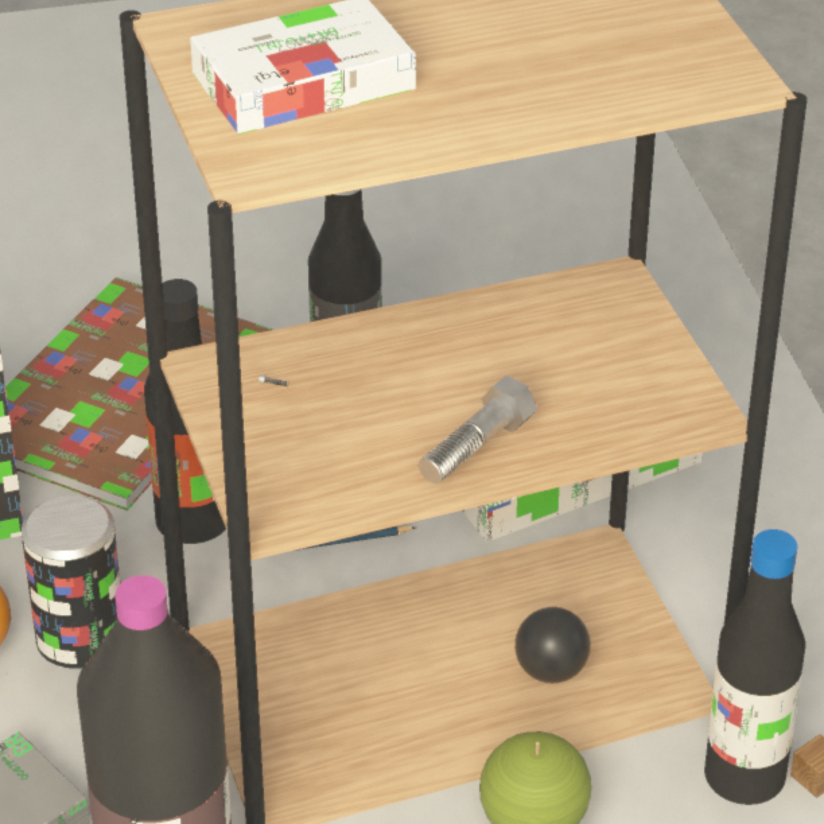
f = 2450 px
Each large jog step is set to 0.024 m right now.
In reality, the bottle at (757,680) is 0.06 m wide.
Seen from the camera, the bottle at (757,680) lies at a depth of 1.68 m.
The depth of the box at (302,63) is 1.44 m.
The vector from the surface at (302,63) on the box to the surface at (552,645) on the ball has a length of 0.55 m.
